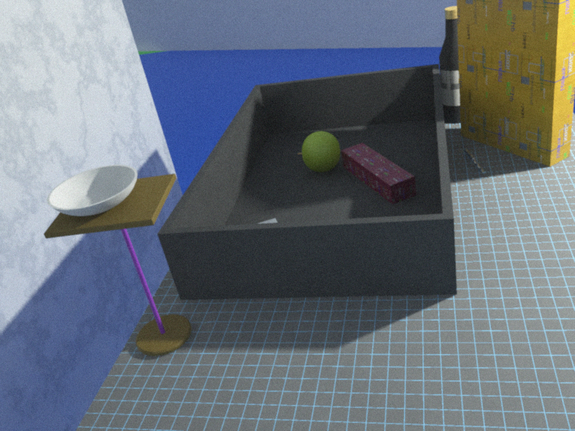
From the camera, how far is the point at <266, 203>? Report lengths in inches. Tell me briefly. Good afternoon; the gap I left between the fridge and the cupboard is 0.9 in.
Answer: Approximately 42.5 in.
